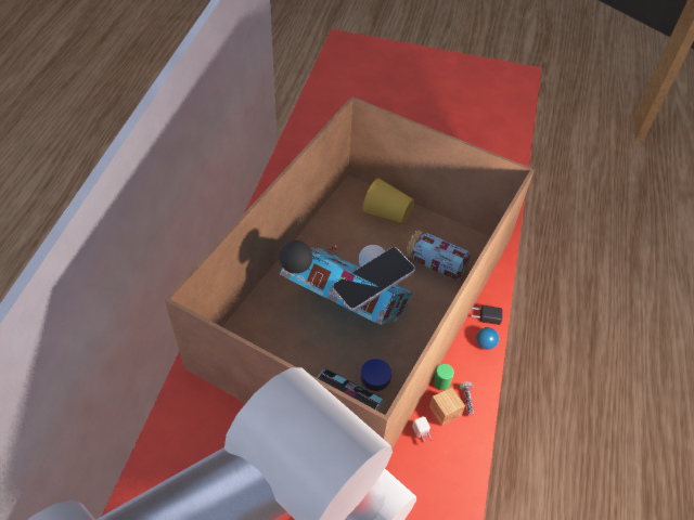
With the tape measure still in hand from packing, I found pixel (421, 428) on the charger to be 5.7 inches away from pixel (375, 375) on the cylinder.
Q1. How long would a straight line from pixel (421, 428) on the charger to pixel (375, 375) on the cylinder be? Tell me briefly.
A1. Straight line: 5.7 inches.

